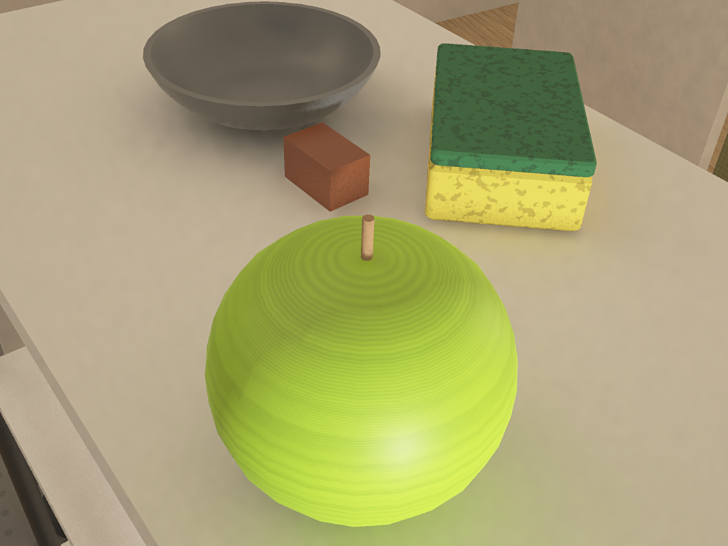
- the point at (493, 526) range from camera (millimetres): 199
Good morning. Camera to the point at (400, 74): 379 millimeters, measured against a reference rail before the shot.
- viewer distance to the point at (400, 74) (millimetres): 379
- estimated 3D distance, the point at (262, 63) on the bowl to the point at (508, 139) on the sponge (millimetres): 141
